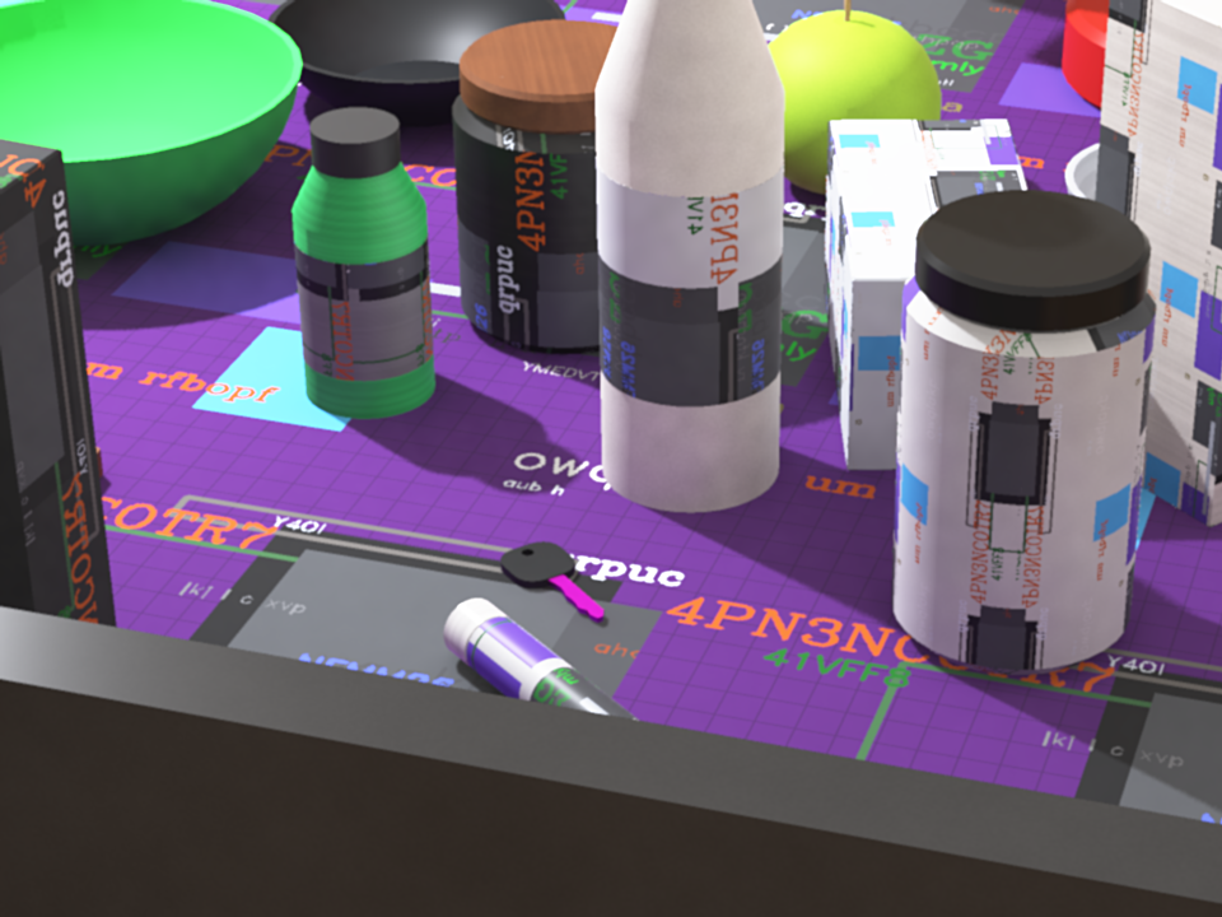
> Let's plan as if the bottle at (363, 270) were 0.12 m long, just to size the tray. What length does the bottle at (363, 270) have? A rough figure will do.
I make the bottle at (363, 270) about 0.11 m.
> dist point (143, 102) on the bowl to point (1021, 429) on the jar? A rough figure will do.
Roughly 0.52 m.
